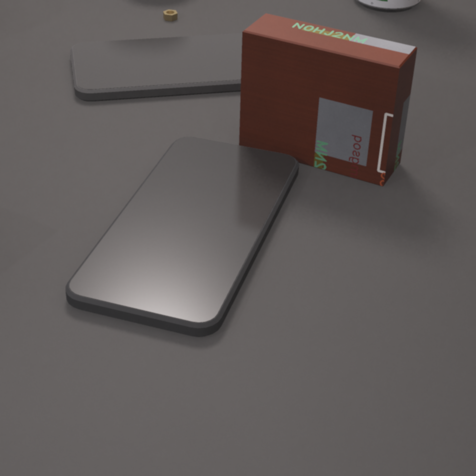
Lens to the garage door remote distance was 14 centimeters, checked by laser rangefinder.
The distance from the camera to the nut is 69 centimeters.
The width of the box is 9 centimeters.
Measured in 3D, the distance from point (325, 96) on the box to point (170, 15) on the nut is 23 centimeters.
